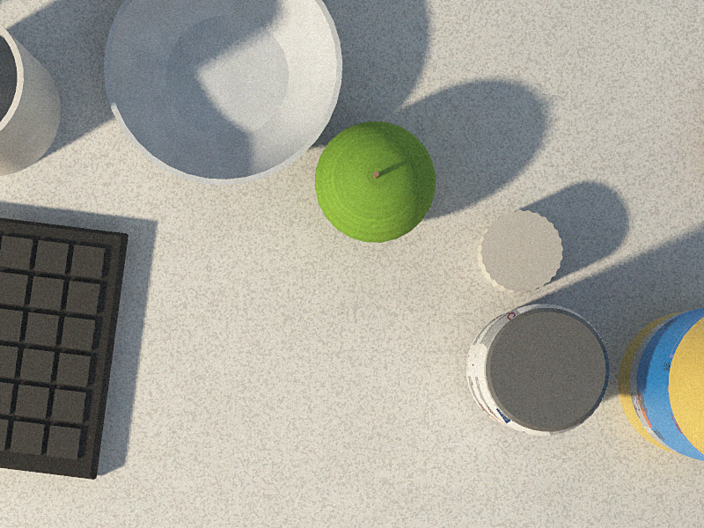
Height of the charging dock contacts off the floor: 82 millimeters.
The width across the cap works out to 43 millimeters.
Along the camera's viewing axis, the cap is 925 millimeters out.
